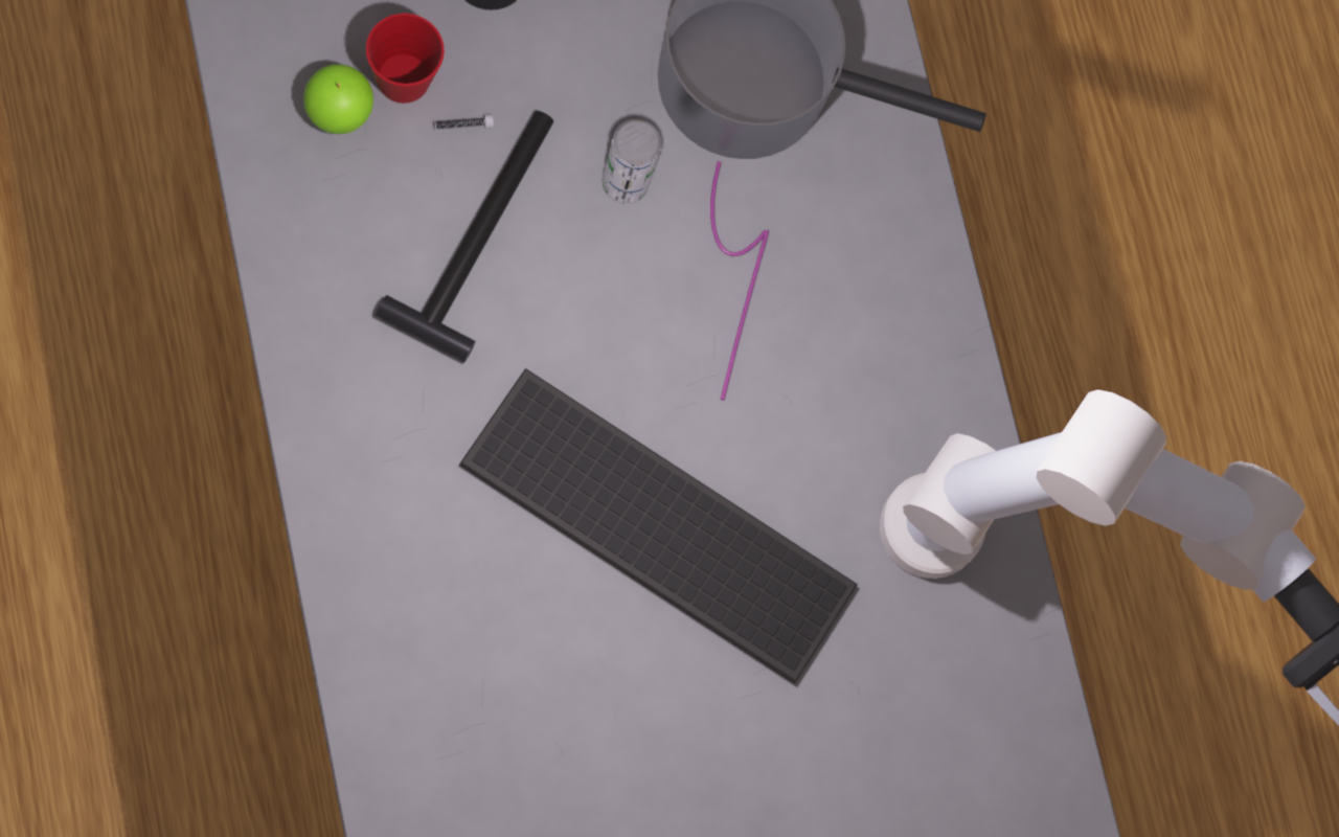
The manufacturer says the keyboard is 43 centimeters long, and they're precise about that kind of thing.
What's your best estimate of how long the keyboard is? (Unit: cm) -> 43
